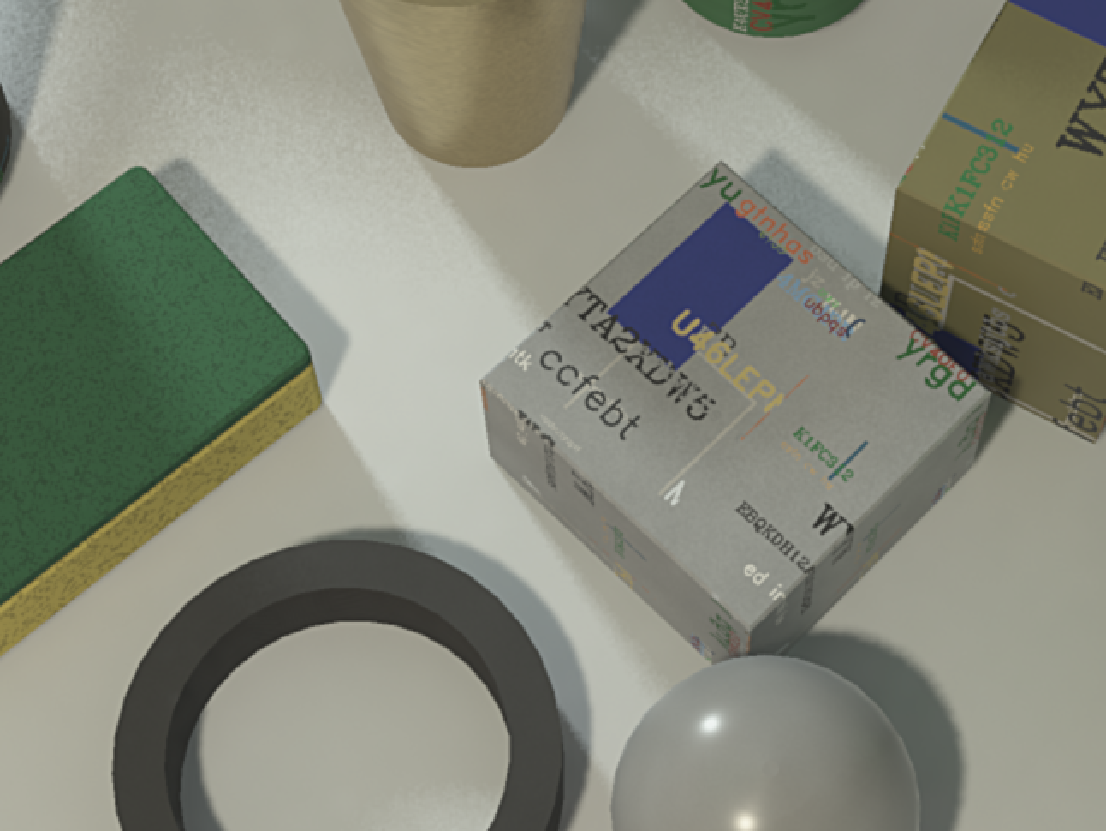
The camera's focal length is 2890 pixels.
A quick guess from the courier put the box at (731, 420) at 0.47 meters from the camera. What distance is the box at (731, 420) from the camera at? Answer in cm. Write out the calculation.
Real span ≈ 9.3 cm
Edge pixels: (587, 281), (881, 556)
Span in the image = sqrt((881 - 587)^2 + (556 - 281)^2) = 403 px
Distance = focal length * real span / span in the image = 2890 * 9.3 / 403 = 66.7 cm
